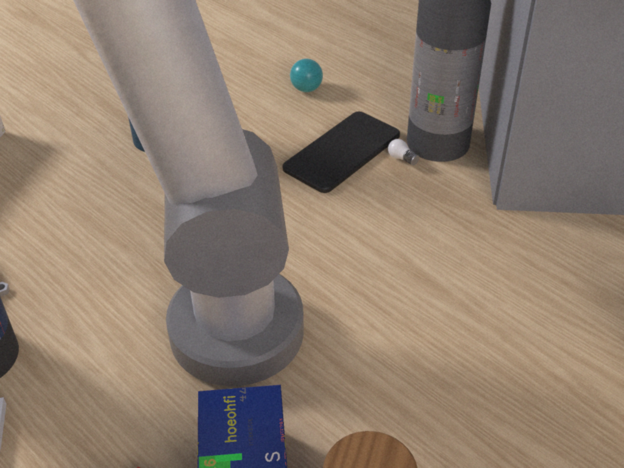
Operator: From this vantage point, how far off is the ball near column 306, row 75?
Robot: roughly 106.5 cm
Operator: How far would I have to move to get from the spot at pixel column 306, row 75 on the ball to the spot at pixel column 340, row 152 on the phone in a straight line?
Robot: roughly 13.4 cm
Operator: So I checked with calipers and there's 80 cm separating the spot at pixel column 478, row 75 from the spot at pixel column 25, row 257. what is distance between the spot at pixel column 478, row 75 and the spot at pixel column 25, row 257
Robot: 80 cm
